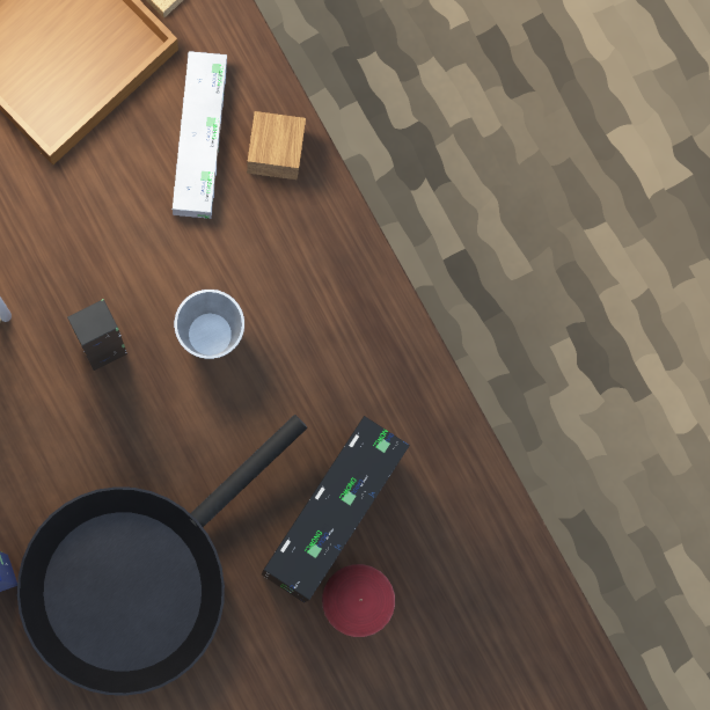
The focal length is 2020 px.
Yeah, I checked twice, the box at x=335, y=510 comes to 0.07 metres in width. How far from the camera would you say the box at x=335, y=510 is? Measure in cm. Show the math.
Actual span = 7.0 cm, as given
Edges: (312, 494), (357, 524)
Span in the image = sqrt((357 - 312)**2 + (524 - 494)**2) = 54 px
Distance from the camera = focal length * actual span / span in the image = 2020 * 7.0 / 54 = 261.9 cm
